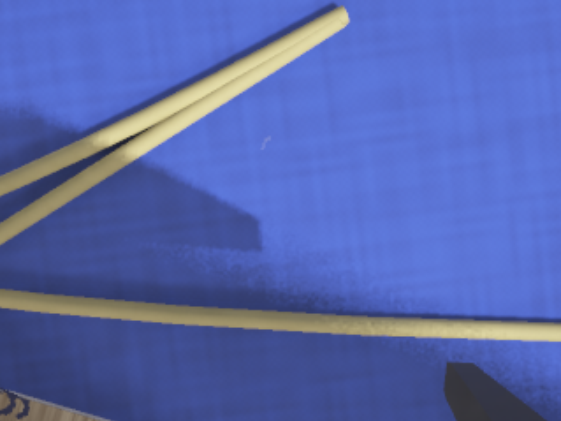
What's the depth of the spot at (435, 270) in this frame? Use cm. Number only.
15
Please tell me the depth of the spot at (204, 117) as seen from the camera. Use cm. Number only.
14.4
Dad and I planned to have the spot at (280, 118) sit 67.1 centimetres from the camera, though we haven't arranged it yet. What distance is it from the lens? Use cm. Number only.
14.5
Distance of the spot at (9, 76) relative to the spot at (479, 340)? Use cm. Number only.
11.3
